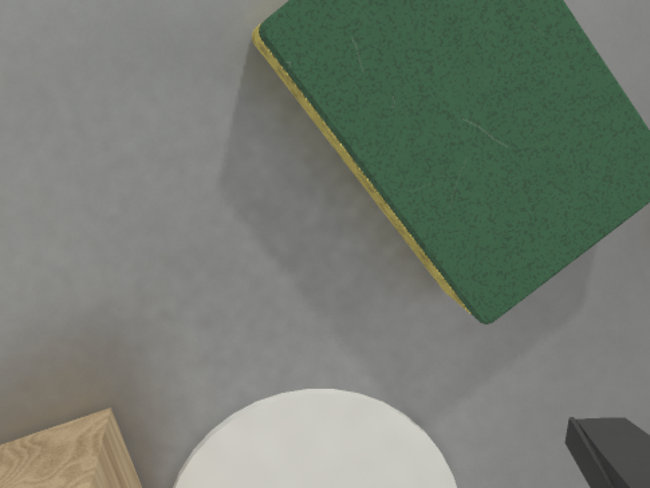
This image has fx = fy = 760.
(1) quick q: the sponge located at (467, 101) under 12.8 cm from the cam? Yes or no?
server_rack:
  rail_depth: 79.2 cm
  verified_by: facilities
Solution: No.
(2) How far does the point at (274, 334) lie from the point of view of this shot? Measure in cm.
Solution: Maybe 24.1 cm.
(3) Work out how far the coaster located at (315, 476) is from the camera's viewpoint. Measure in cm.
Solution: 24.9 cm, roughly.
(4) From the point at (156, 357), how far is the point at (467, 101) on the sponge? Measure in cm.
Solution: approx 12 cm
